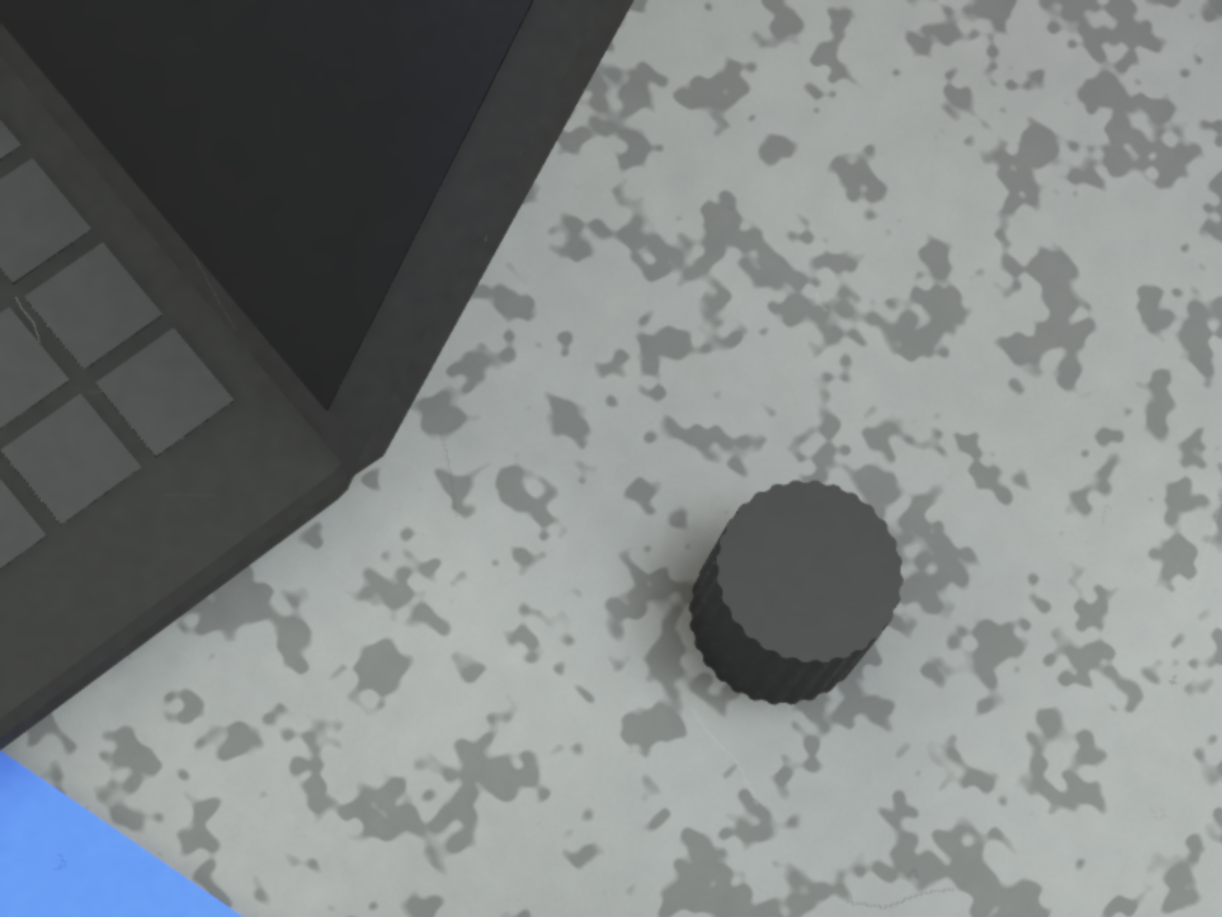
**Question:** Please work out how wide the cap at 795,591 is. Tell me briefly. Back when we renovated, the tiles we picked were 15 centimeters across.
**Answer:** The cap at 795,591: about 3 centimeters.

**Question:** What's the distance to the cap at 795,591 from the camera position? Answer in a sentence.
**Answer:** The camera is 52 centimeters from the cap at 795,591.

